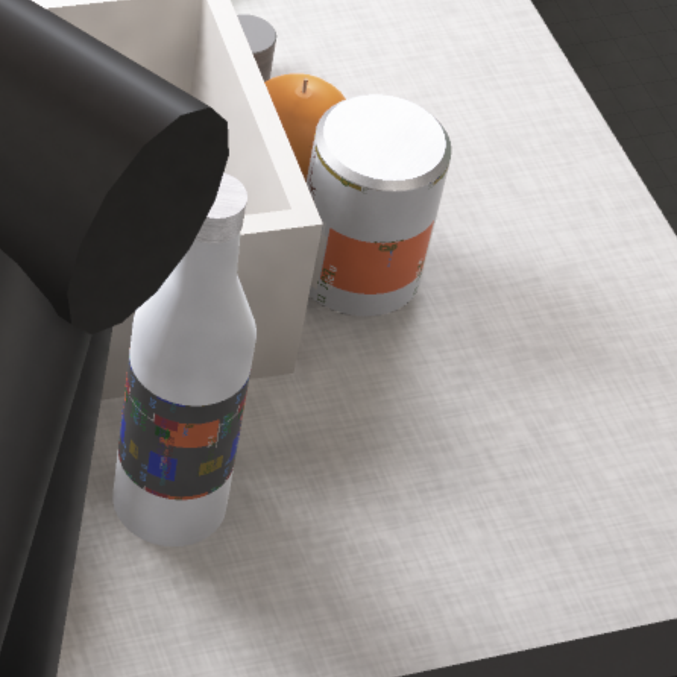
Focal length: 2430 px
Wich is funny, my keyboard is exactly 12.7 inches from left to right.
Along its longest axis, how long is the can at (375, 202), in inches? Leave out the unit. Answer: 4.9
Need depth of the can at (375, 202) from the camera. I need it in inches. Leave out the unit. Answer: 51.2
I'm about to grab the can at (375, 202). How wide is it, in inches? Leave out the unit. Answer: 2.7
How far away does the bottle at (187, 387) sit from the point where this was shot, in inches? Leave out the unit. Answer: 45.8
